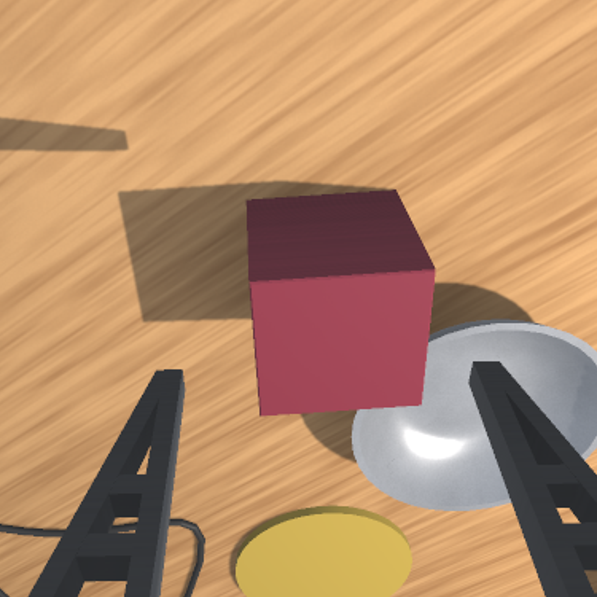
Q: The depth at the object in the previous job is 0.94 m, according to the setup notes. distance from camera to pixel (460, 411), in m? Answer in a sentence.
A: Relative to the camera, pixel (460, 411) sits at a depth of 0.262 m.
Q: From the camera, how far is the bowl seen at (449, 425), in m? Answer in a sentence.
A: In camera coordinates, the bowl seen at (449, 425) has a depth of 0.266 m.
